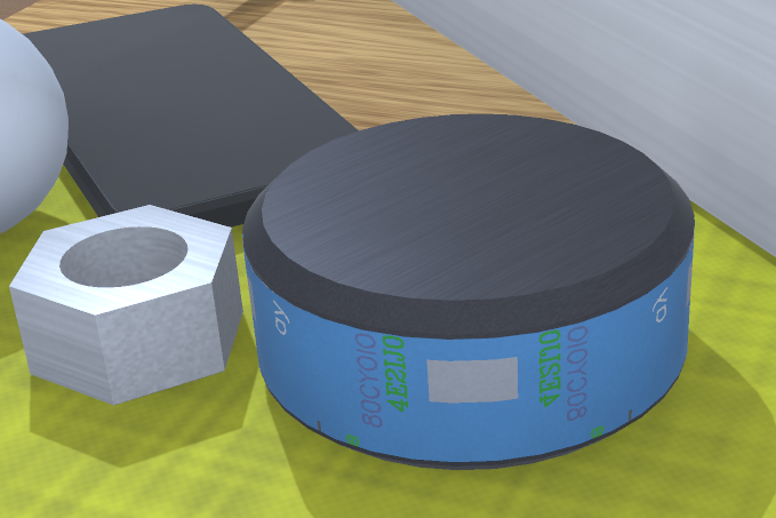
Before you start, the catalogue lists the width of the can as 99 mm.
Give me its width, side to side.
The can measures 99 mm across.
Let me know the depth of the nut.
Seen from the camera, the nut lies at a depth of 310 mm.
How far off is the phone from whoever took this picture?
Measured from the camera, the phone is 436 mm away.
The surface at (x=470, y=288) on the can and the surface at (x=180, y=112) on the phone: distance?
A string stretched from the surface at (x=470, y=288) on the can to the surface at (x=180, y=112) on the phone would measure 198 mm.
